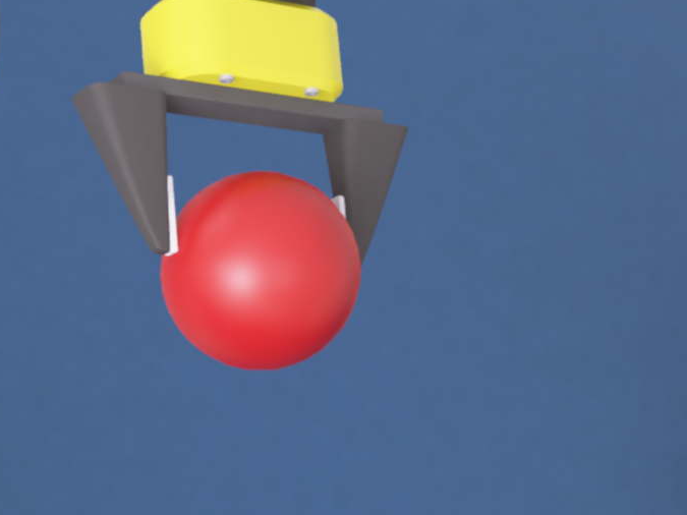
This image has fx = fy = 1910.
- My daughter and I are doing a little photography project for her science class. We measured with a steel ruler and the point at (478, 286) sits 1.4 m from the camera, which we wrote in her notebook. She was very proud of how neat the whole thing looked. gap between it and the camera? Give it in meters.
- 1.4 m
